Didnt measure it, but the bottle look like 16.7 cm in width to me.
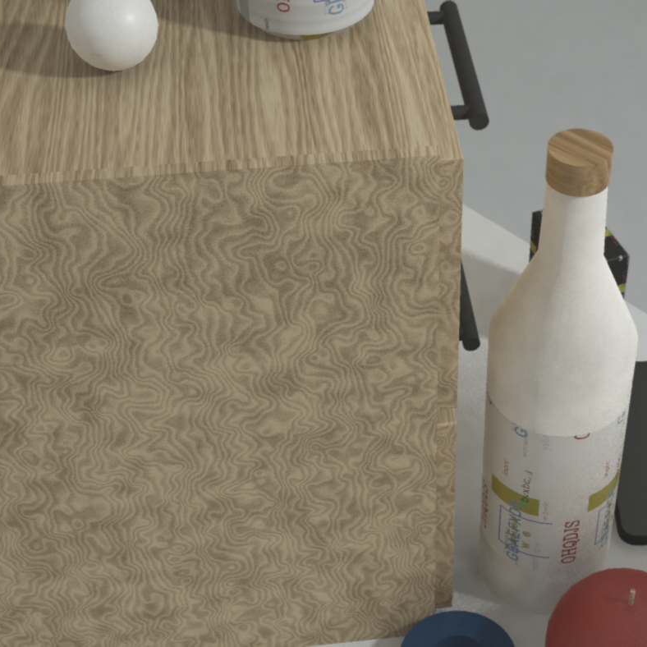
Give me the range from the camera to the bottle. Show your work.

Real span ≈ 7.3 cm
Edge pixels: (487, 367), (632, 375)
Span in the image = √((632 - 487)² + (375 - 367)²) = 145 px
Focal length ≈ 1410 px
Depth = focal length · real span / span in the image = 1410 · 7.3 / 145 = 71.0 cm
